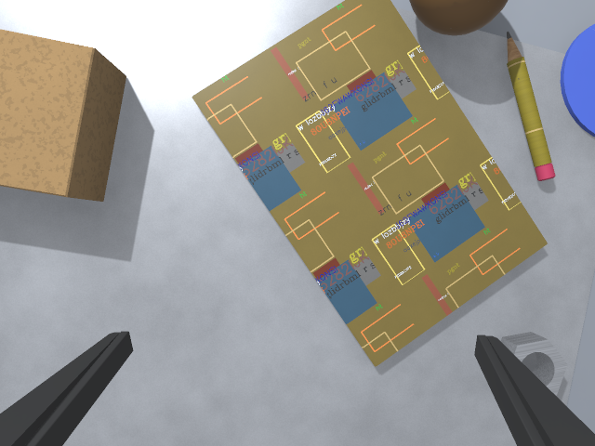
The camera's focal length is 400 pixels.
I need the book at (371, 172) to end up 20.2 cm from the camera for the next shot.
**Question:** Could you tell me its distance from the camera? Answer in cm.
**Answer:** Close to 27 cm.

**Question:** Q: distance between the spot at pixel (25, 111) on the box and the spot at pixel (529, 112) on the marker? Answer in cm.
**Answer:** About 31.5 cm, straight-line.

